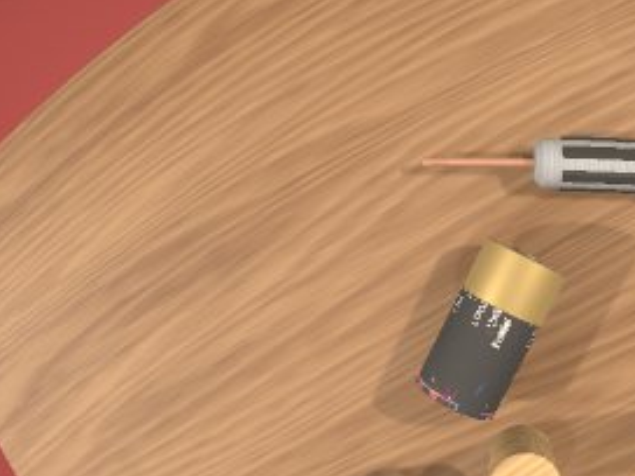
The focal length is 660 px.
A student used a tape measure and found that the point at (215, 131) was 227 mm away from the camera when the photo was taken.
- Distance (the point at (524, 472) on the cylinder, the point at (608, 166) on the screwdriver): 93 mm.
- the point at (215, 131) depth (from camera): 227 mm.
